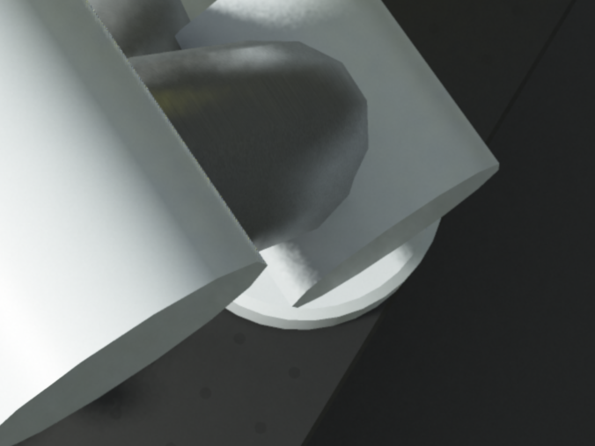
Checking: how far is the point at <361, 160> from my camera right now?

0.509 m.

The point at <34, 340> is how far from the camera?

0.354 m.

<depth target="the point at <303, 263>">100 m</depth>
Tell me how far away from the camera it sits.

That 100 m doesn't fit this picture. I'd estimate 0.521 m.

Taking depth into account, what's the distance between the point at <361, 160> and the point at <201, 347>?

0.167 m.

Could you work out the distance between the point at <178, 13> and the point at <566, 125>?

0.93 m.

